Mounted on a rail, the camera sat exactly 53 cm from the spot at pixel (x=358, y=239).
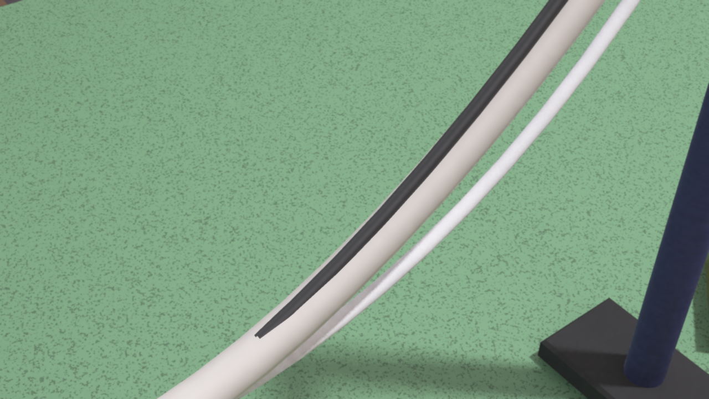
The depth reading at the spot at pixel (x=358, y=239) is 53 cm.
